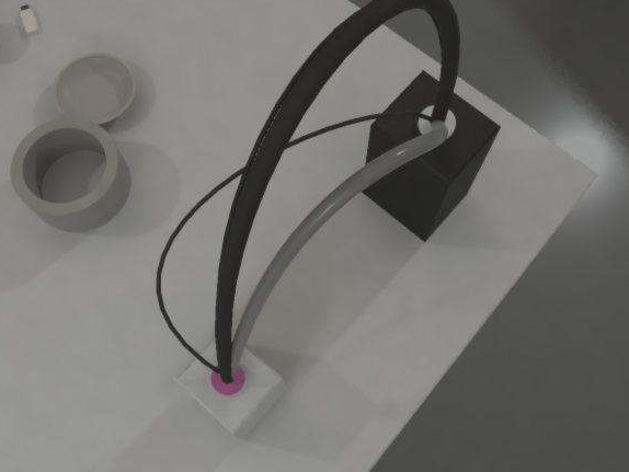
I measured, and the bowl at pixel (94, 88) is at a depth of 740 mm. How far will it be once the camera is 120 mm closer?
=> 620 mm
